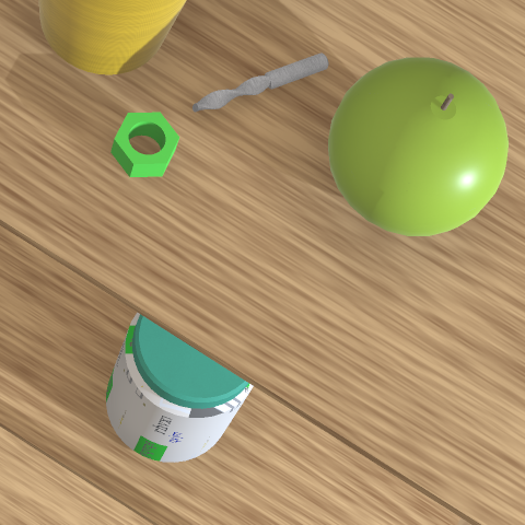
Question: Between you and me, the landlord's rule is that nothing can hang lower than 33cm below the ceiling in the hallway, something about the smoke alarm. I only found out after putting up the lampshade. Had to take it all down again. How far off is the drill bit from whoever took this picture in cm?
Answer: 72.1 centimetres

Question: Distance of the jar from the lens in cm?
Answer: 82.7 centimetres

